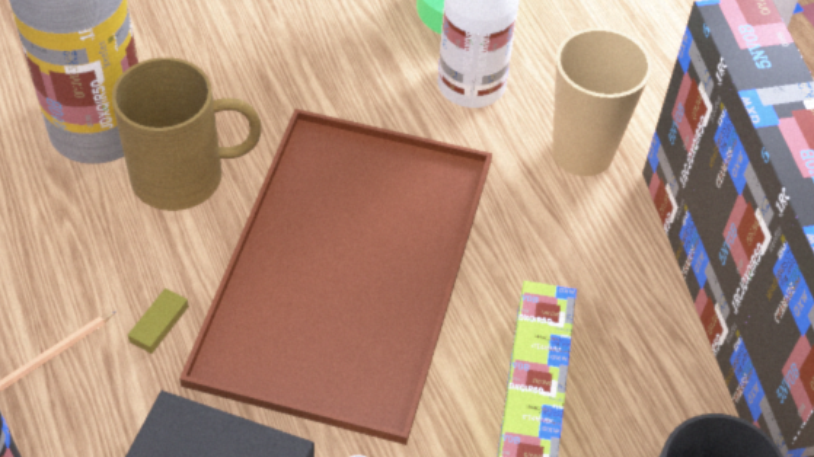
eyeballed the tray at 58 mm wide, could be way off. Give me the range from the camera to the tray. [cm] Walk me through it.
Physical span ≈ 17.9 cm
Opposite edges: (239, 240), (448, 303)
Span in pixels = √((448 − 239)² + (303 − 240)²) = 218 px
Focal length ≈ 1280 px
Distance from the camera = focal length × physical span / span in pixels = 1280 × 17.9 / 218 = 105.1 cm
